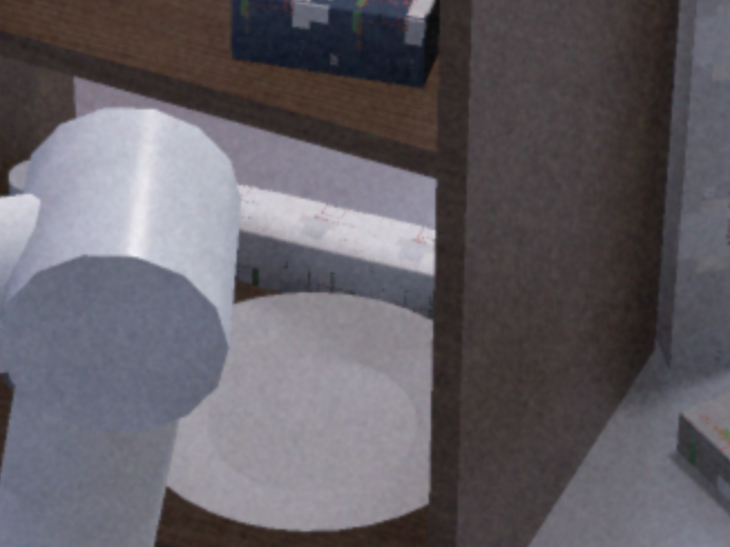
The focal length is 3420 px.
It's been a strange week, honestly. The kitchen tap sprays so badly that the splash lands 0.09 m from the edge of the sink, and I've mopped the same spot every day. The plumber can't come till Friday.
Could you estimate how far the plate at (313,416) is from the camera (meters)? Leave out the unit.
1.87
